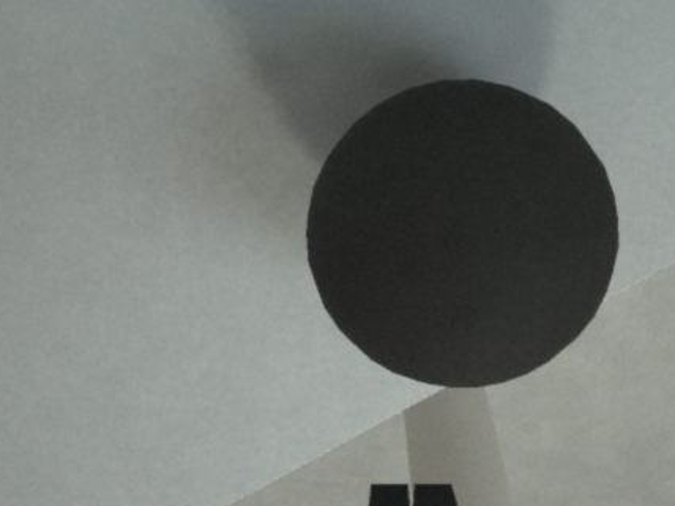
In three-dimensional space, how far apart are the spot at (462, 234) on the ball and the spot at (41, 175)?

Roughly 11.9 centimetres.

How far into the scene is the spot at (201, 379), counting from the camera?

Roughly 22.3 centimetres.

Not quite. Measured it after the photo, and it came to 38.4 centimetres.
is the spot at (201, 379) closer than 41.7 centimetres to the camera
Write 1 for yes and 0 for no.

1

